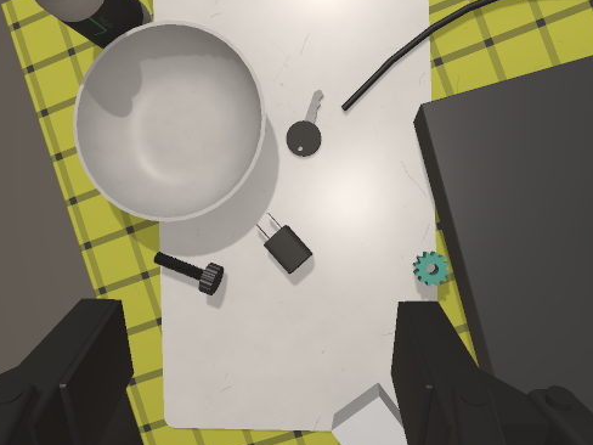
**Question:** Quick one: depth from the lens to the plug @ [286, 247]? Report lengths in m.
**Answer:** ~0.359 metres

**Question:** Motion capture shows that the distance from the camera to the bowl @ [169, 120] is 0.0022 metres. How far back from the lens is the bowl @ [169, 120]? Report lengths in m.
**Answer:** It looks closer to 0.387 metres, so I'd double-check that 0.0022 metres.

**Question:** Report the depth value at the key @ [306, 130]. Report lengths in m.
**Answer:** ~0.371 metres

